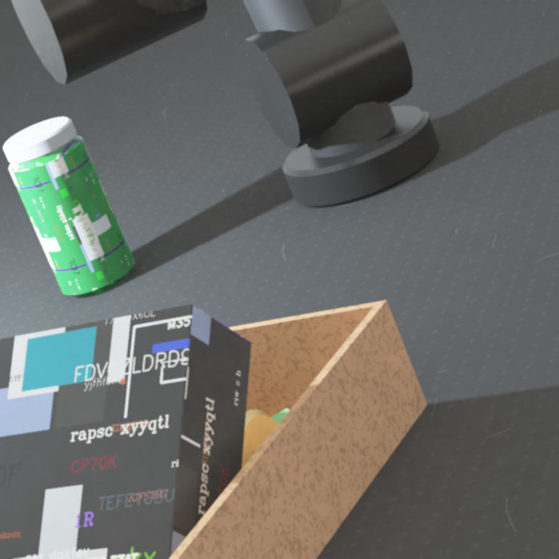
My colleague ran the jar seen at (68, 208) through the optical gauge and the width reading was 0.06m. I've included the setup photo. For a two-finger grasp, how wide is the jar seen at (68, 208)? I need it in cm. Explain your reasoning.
True span = 6.0 cm (from the question)
So the width is 6.0 cm.
